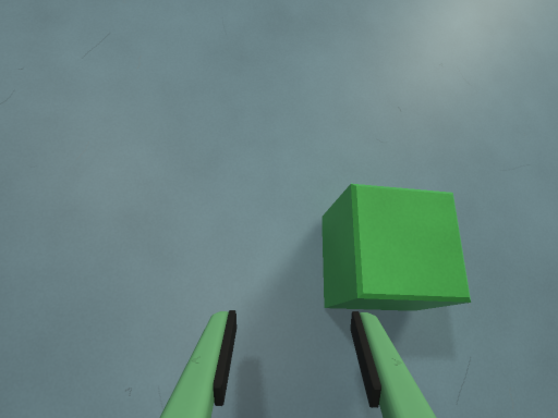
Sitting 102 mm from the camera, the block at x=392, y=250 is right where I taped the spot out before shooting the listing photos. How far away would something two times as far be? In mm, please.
204 millimetres

